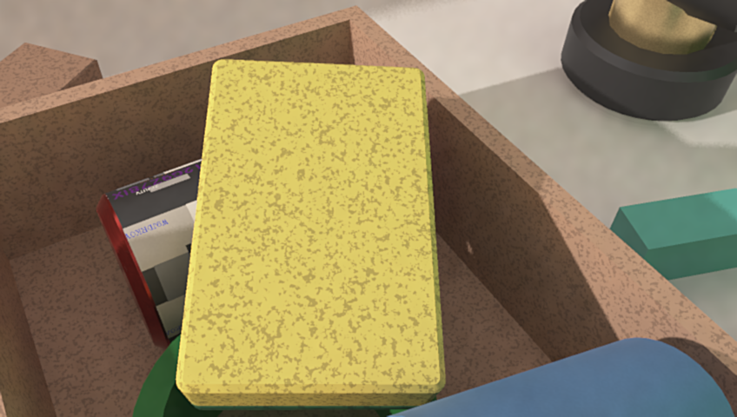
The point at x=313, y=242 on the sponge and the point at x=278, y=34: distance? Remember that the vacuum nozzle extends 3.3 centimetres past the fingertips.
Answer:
14.4 centimetres.
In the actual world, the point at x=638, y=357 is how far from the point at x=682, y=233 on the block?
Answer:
13.1 centimetres.
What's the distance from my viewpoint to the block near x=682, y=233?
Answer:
28.7 centimetres.
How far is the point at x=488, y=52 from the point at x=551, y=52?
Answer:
4.3 centimetres.
